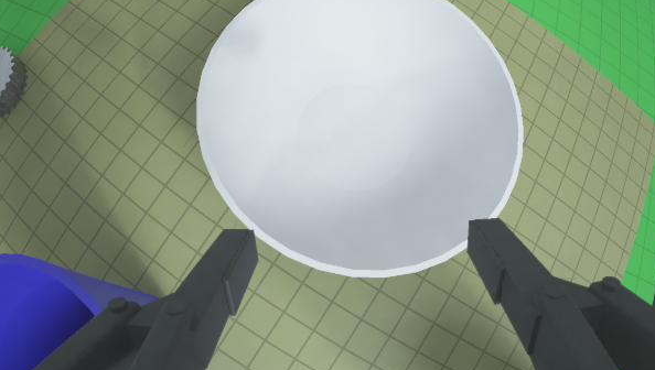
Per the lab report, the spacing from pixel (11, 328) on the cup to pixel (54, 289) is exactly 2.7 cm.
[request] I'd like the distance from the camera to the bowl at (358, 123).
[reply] 23.1 cm
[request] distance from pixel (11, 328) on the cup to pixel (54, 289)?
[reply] 2.7 cm
